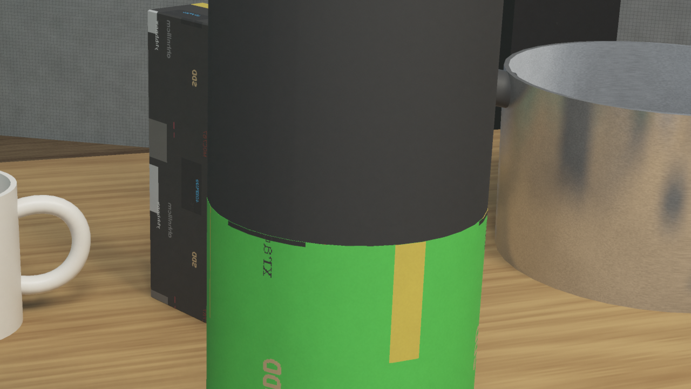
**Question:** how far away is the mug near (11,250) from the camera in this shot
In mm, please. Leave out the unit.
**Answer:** 644

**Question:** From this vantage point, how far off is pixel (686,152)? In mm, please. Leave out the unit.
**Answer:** 683

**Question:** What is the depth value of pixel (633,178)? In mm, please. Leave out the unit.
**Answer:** 695

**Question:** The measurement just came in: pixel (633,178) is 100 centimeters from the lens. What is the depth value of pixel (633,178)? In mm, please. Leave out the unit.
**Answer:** 1000

